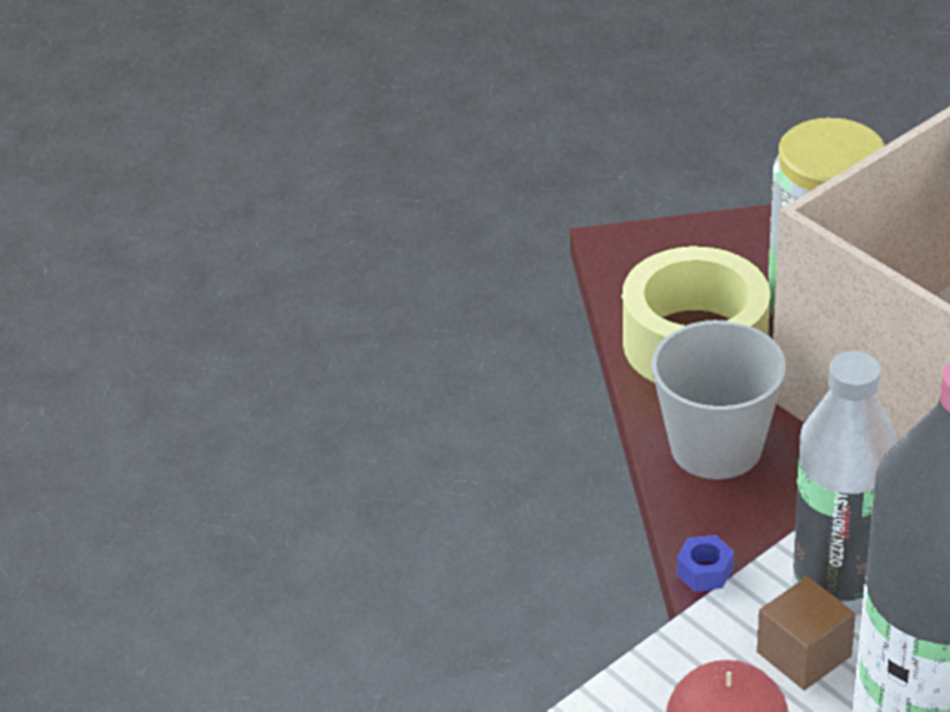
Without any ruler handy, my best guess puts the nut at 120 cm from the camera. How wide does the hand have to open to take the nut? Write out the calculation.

Depth ≈ 140.7 cm
Opposite edges: (677, 563), (732, 563)
Size in pixels = 732 - 677 = 55 px
Focal length ≈ 2170 px
True size = depth * size in pixels / focal length = 140.7 * 55 / 2170 = 3.6 cm
